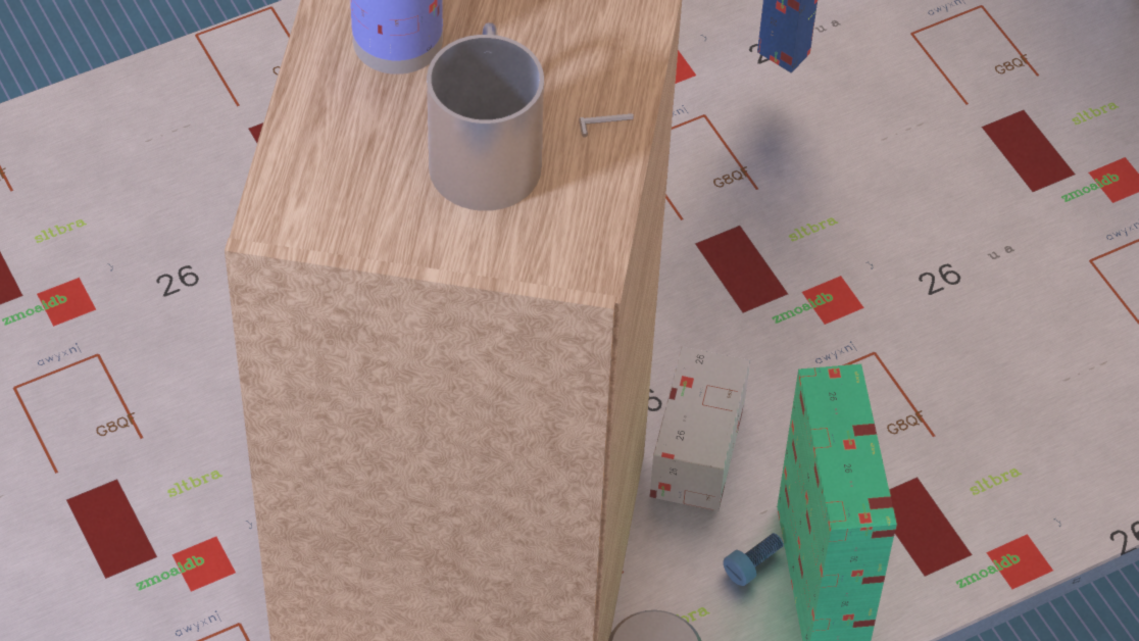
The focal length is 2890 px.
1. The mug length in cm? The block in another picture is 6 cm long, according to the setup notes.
13
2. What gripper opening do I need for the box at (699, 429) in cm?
7
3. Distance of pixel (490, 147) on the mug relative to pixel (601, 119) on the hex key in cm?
13
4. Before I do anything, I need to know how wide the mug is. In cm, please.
8
